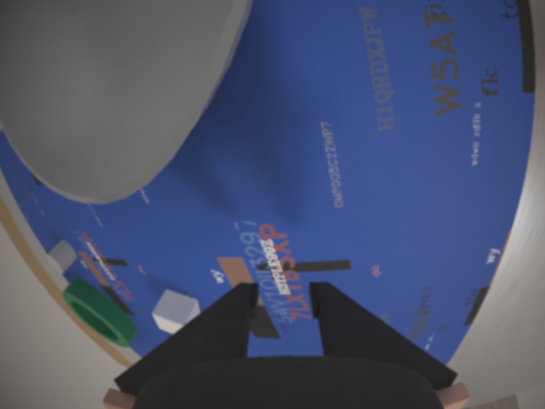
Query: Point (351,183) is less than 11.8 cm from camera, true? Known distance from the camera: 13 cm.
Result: No
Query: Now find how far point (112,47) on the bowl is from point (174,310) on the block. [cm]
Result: Approximately 20.9 cm
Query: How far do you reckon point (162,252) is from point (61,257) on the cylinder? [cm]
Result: Approximately 16.6 cm
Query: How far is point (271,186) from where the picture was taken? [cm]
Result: Approximately 14.2 cm
